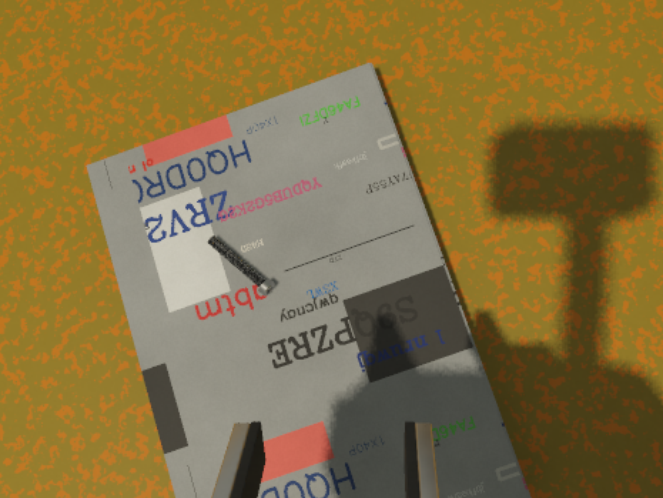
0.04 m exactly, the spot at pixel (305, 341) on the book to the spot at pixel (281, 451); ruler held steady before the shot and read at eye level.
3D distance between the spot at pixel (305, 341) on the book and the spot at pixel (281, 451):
0.04 m.
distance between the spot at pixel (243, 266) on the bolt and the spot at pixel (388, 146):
0.07 m.
